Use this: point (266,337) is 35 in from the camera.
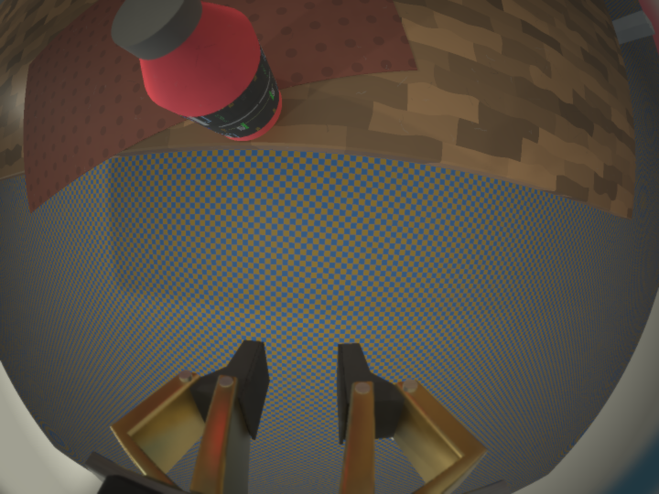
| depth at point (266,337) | 35 in |
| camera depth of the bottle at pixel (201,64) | 2 in |
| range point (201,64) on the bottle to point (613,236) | 74 in |
